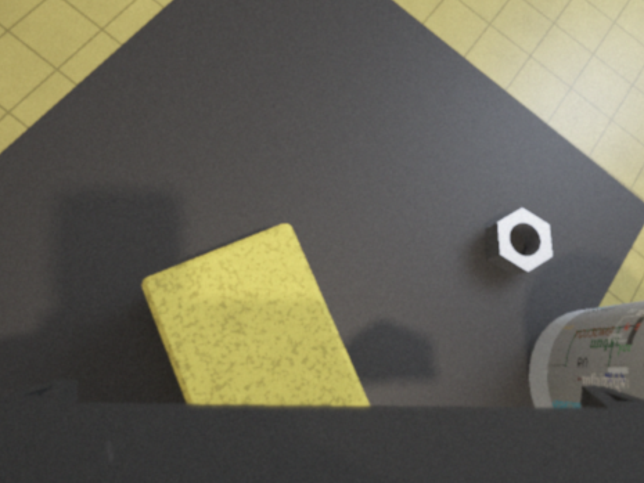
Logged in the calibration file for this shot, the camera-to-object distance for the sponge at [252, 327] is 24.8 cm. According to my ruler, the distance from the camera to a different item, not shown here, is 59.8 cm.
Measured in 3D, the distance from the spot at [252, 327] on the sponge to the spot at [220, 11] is 18.9 cm.
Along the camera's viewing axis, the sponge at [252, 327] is 24.8 cm out.
